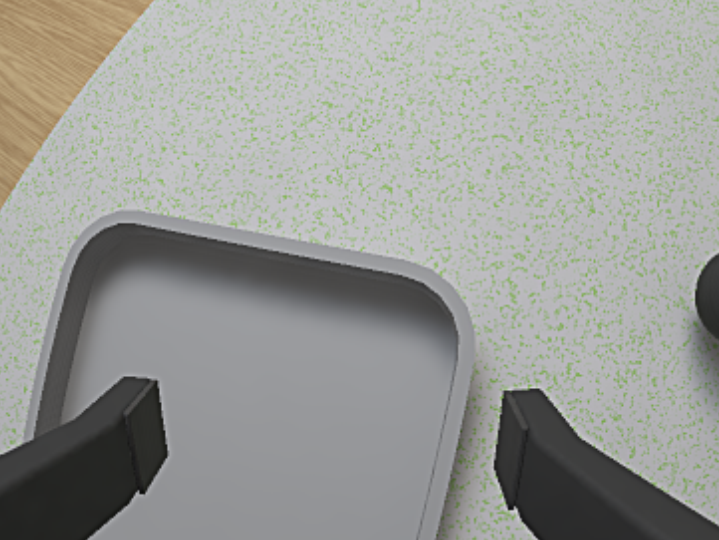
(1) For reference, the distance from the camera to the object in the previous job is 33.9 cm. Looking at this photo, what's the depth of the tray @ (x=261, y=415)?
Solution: I'd say 27.3 cm.
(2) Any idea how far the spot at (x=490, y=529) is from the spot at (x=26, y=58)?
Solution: Approximately 153.9 cm.
